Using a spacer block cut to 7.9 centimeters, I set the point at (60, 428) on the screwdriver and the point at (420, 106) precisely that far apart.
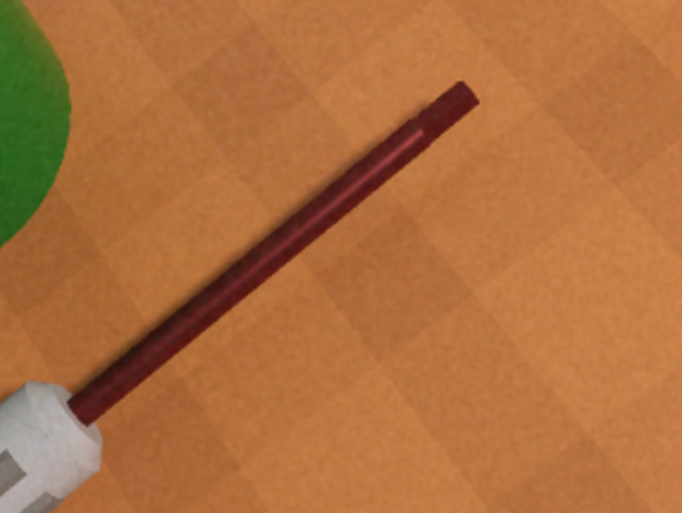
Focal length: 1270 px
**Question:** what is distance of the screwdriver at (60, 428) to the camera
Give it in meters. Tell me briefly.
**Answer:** The depth is 0.192 m.

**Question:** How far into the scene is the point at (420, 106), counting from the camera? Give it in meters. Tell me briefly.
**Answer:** The camera is 0.214 m from the point at (420, 106).

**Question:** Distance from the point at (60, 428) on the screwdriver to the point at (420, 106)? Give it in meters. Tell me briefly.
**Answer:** You said it's 0.079 m.

